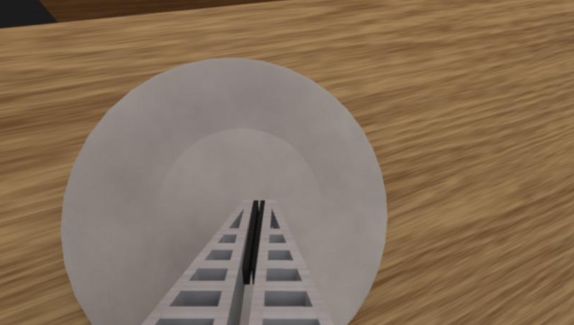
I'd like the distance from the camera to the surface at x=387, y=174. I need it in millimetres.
237

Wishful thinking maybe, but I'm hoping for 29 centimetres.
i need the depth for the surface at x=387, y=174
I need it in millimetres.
237

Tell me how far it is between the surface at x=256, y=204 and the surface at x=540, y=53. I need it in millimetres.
392

